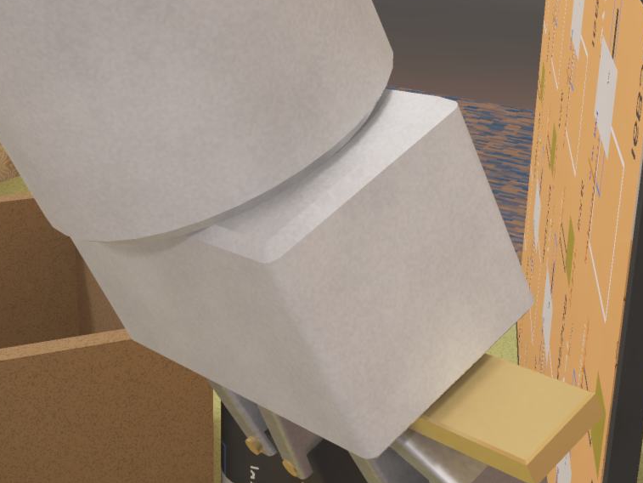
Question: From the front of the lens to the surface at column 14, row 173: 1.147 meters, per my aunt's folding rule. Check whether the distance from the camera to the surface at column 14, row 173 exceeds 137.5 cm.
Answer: no

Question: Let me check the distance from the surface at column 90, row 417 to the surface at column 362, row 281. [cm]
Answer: 38.9

